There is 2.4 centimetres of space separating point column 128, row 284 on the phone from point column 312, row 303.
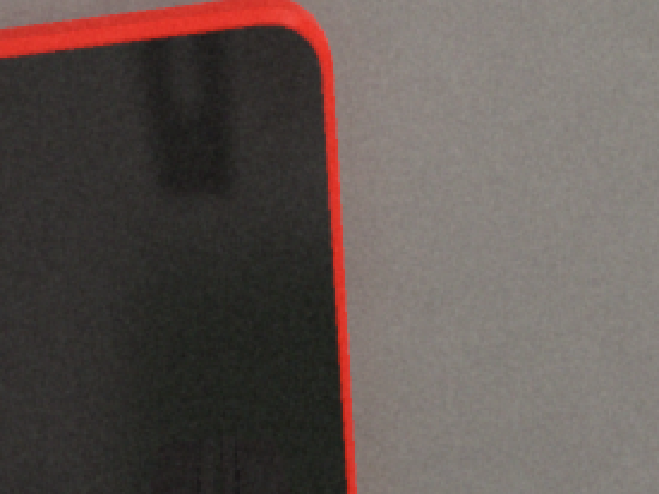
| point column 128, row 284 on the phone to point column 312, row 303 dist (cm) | 2.4 |
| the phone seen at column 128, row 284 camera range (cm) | 12.4 |
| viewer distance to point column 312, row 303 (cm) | 13 |
